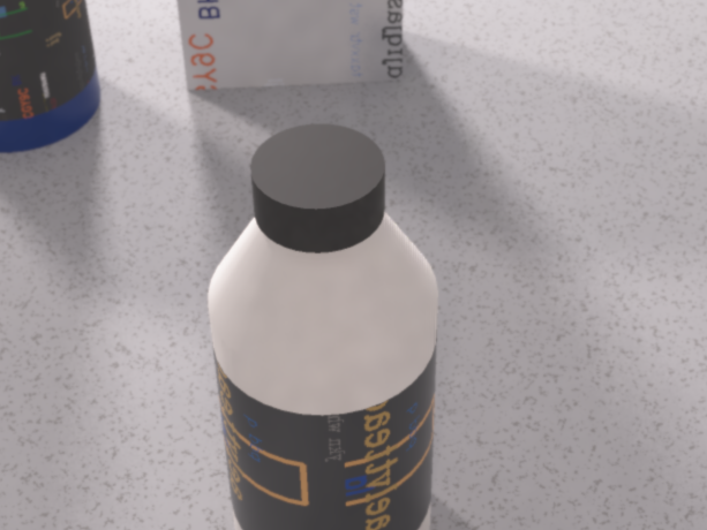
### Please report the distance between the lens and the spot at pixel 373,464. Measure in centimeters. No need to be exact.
35

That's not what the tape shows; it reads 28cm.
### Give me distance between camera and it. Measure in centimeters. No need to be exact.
28

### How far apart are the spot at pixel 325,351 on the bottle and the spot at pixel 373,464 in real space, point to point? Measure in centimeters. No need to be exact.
3

